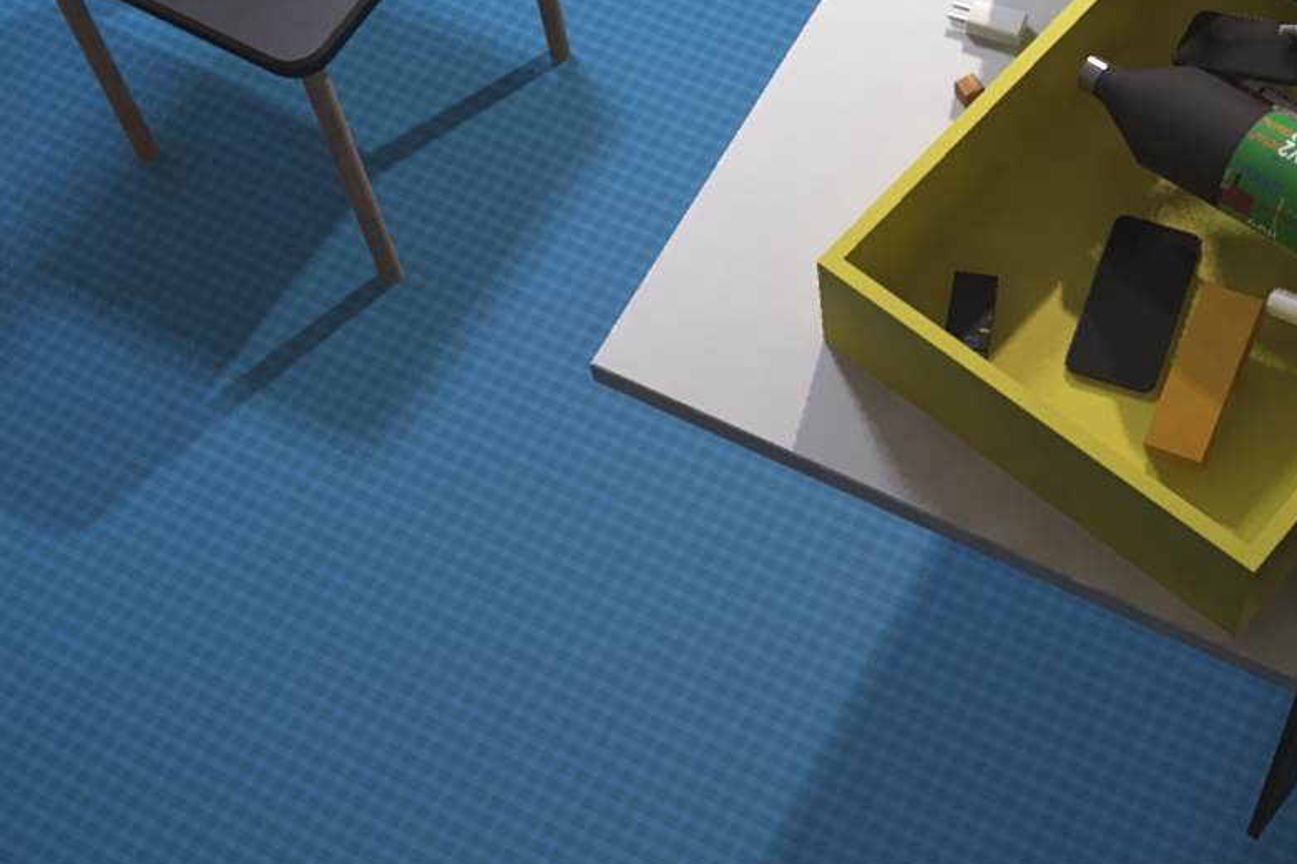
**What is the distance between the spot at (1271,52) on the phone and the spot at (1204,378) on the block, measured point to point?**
Around 0.3 metres, point to point.

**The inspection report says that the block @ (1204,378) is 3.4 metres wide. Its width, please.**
3.4 metres can't be right. It looks like about 0.05 metres.

